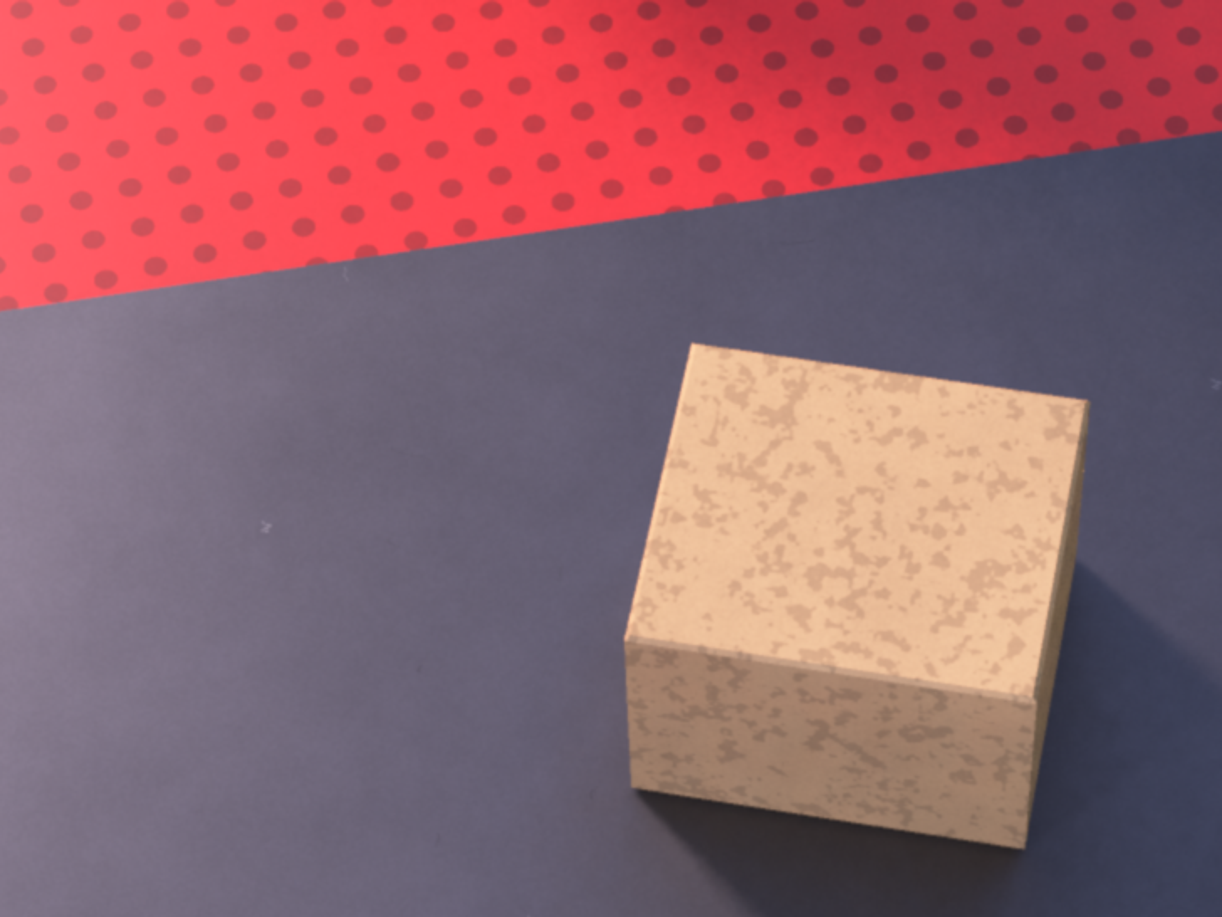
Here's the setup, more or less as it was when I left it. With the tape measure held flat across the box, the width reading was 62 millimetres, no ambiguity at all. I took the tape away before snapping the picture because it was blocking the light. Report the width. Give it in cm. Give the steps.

True size ≈ 6.2 cm (given)
There's nothing to calculate: the width is 6.2 cm.
